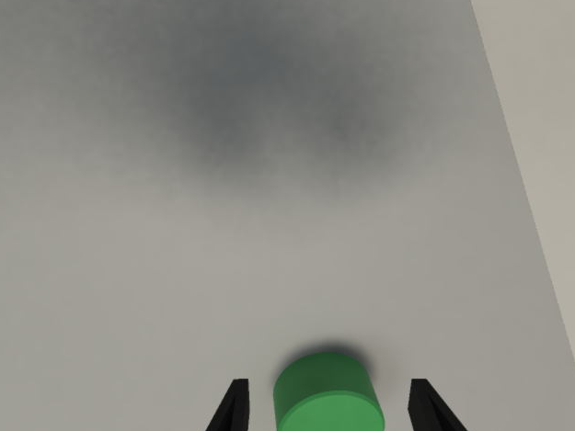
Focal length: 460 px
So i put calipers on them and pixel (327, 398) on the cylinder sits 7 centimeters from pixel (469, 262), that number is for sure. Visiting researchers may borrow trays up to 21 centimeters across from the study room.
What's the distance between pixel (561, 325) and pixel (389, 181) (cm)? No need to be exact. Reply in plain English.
It comes to 10 centimeters.

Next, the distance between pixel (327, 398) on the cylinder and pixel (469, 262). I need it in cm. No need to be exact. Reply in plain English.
According to the information above, 7 centimeters.

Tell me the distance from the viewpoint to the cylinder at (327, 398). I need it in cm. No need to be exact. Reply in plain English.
16 centimeters from the camera.

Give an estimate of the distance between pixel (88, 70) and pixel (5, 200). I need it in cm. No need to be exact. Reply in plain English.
I get 5 centimeters.

